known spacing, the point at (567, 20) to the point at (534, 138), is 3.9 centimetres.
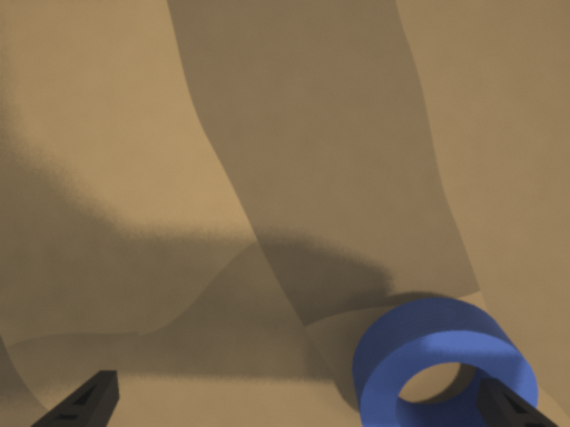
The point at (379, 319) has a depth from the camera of 18.6 centimetres.
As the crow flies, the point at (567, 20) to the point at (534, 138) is 3.9 centimetres.
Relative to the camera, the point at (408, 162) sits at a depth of 16.6 centimetres.
